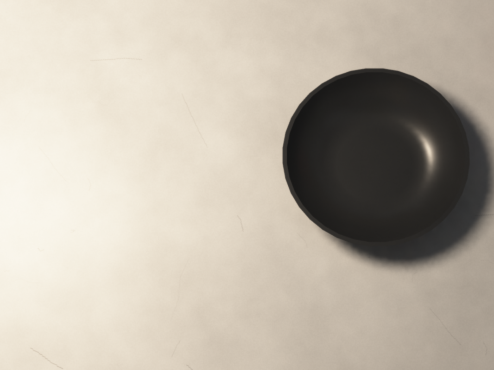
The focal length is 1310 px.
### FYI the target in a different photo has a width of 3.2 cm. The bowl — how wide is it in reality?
Approximately 12.9 cm.

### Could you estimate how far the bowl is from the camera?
Estimated at 93.1 cm.

